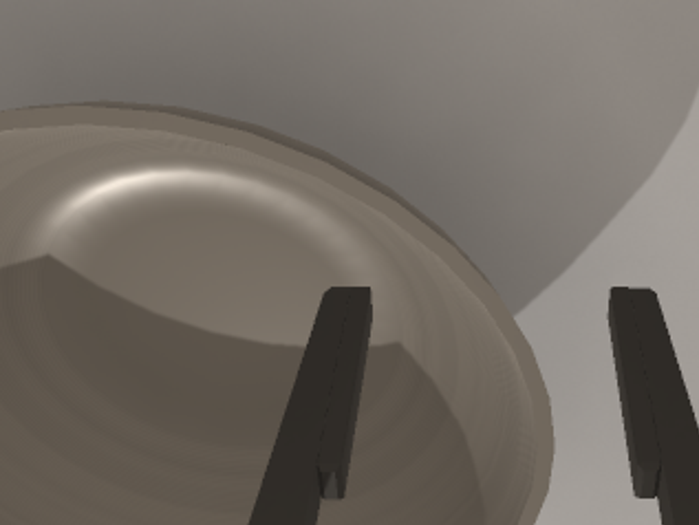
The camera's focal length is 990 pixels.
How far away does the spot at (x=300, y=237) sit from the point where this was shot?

Looks like 190 mm.

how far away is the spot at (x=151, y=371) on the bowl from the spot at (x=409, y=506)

roughly 60 mm

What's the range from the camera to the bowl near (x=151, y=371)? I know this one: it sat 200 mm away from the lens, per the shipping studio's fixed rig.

Using the given value, 200 mm.

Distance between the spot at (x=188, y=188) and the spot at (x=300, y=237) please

20 mm

